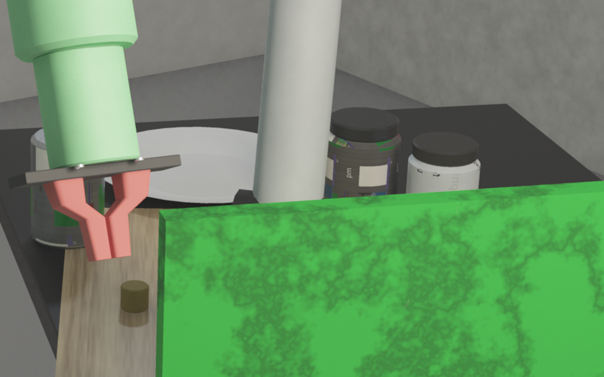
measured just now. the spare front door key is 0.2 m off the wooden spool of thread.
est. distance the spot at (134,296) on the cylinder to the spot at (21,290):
2.1 m
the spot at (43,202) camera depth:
1.9 m
